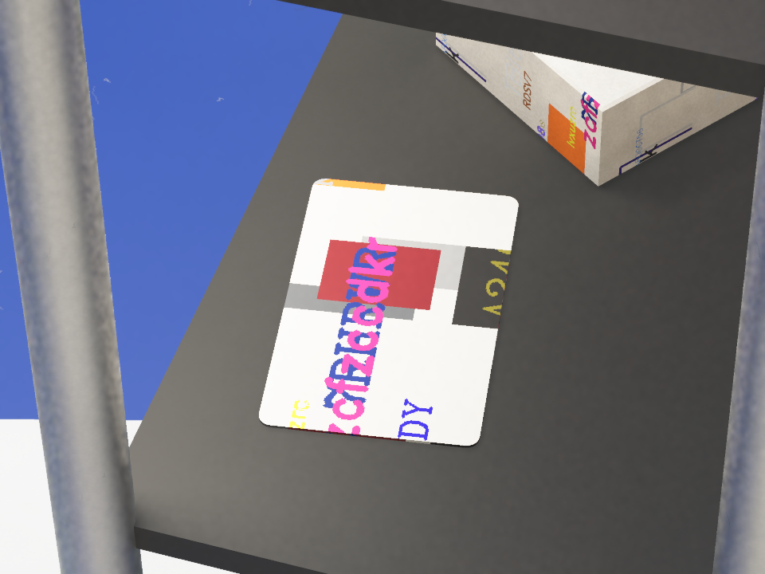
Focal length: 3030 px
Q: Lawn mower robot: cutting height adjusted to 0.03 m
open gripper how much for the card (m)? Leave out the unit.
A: 0.05
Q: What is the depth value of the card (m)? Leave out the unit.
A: 0.76
